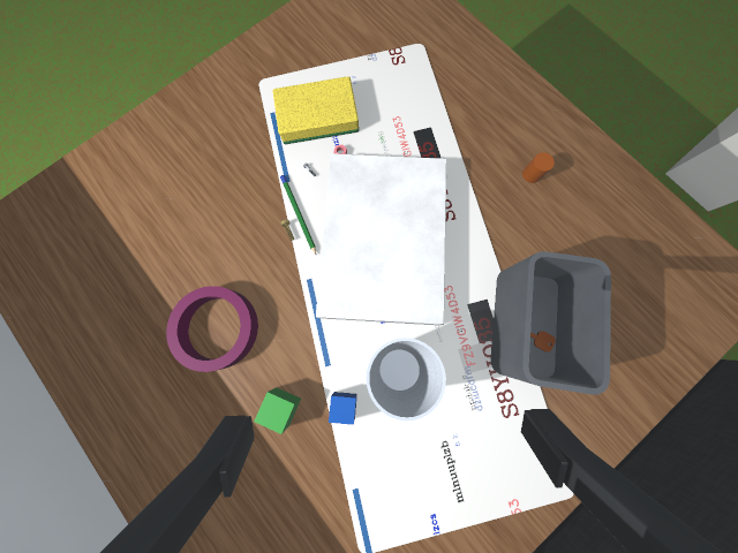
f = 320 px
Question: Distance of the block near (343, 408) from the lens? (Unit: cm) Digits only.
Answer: 35.2

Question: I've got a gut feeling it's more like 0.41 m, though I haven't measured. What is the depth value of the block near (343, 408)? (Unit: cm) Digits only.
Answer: 35.2

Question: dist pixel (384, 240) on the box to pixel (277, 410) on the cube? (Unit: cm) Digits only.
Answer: 23

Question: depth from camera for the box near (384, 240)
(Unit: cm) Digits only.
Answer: 38.5

